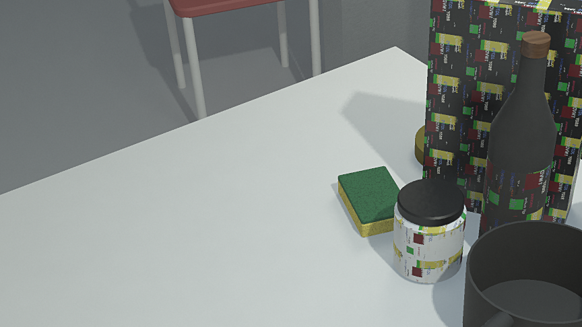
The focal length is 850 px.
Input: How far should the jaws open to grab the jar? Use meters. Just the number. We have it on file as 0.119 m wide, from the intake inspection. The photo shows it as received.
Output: 0.119
